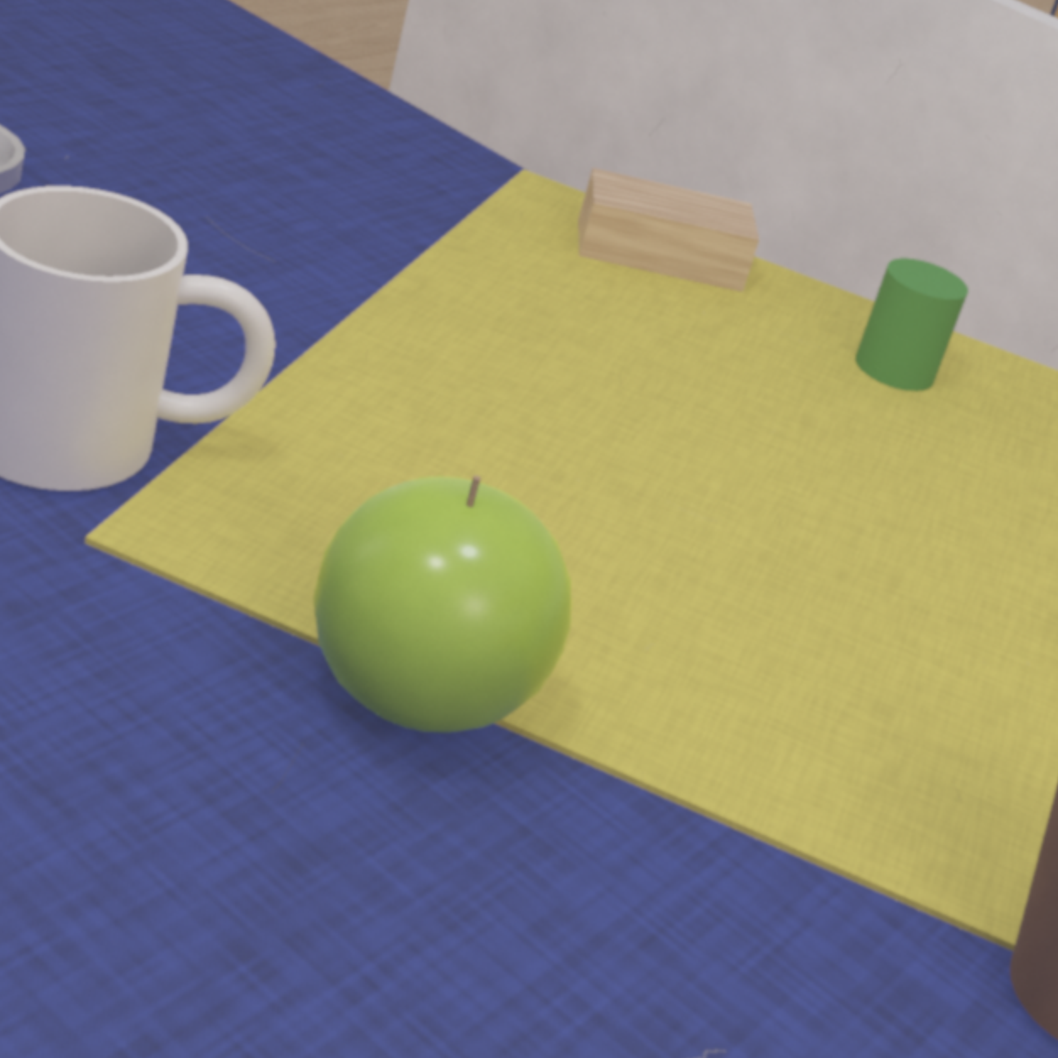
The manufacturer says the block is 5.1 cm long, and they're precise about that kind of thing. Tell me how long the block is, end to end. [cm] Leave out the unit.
5.1
